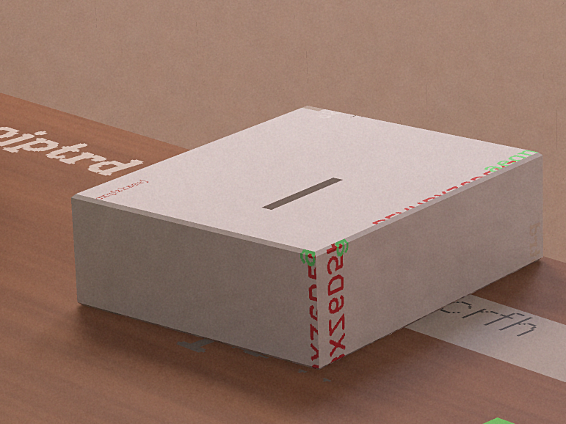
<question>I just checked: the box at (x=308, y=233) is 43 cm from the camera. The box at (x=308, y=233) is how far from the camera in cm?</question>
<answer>43 cm</answer>
